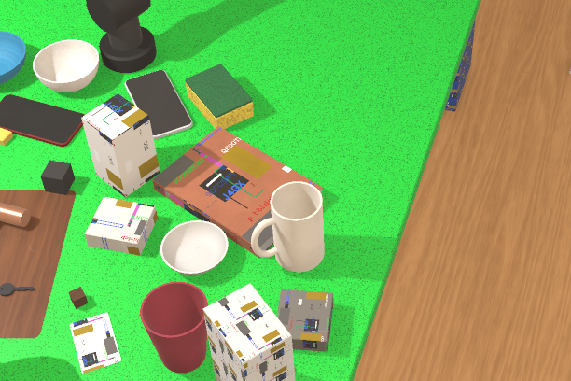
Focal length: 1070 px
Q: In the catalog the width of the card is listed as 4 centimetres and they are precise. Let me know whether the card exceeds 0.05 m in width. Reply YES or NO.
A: NO.
